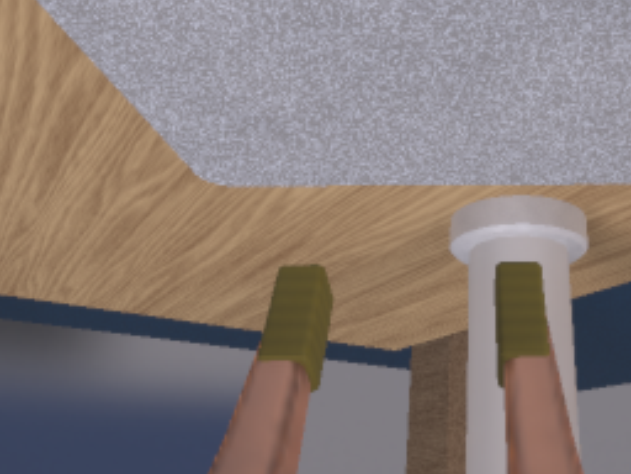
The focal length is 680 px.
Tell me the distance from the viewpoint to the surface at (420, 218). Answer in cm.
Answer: approx. 44.2 cm
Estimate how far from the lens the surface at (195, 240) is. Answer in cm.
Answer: approx. 52.2 cm
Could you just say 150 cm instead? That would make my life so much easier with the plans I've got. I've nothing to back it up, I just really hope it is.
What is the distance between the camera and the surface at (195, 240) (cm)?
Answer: approx. 52.2 cm
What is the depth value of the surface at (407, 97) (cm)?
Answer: approx. 30.2 cm
